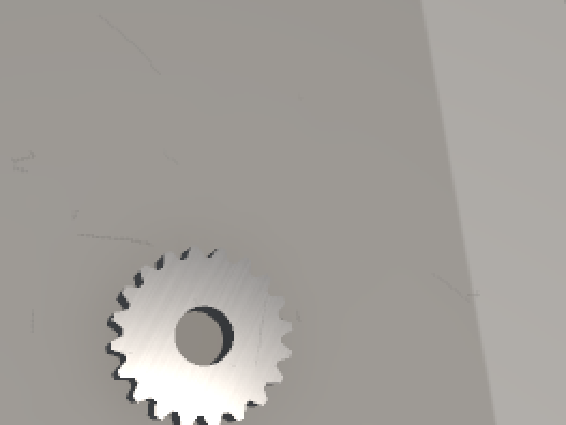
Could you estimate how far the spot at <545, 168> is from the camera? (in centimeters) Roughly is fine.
Close to 23 cm.
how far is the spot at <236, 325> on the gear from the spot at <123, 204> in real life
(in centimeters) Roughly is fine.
About 3 cm, straight-line.
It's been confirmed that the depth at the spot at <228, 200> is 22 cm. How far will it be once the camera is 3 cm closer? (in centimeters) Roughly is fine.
Going by the figure you gave, it's 19 cm.
